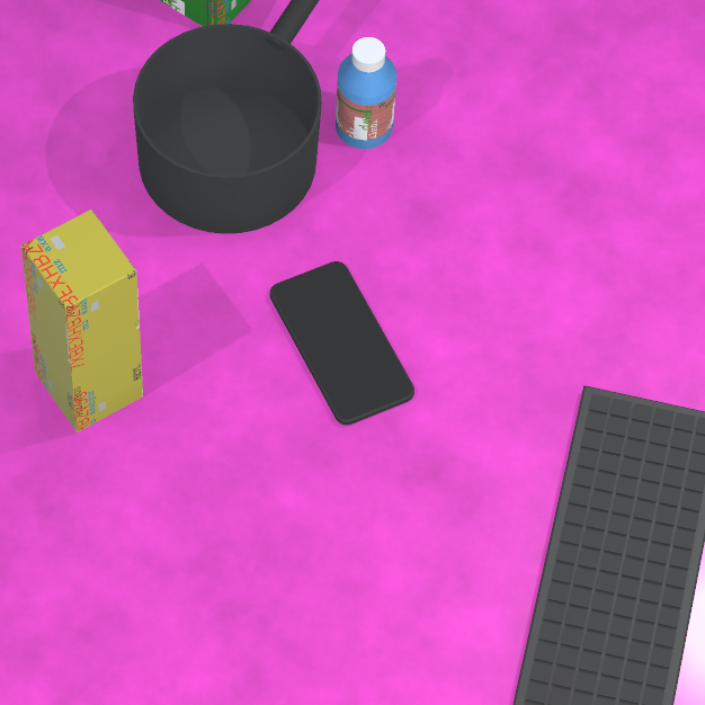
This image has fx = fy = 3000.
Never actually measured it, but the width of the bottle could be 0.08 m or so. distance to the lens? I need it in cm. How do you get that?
Actual span ≈ 5.2 cm
Edge pixels: (336, 91), (394, 94)
Span in the image = √((394 − 336)² + (94 − 91)²) = 58 px
Distance = focal length × actual span ÷ span in the image = 3000 × 5.2 ÷ 58 = 269.0 cm
